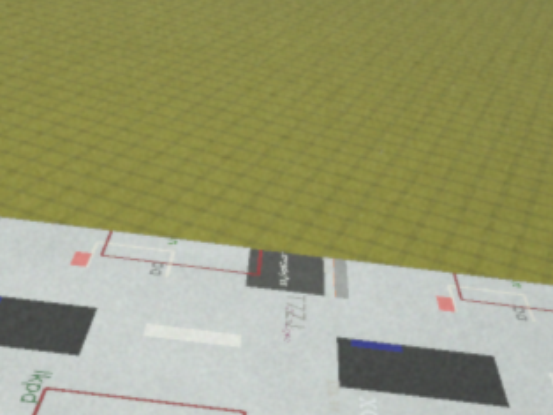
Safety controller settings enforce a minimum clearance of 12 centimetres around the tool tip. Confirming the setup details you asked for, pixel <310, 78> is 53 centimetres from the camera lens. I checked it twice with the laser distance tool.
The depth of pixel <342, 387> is 27 centimetres.
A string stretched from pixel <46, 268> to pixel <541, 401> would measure 17 centimetres.
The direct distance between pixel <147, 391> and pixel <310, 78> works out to 31 centimetres.
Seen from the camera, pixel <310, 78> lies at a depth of 53 centimetres.
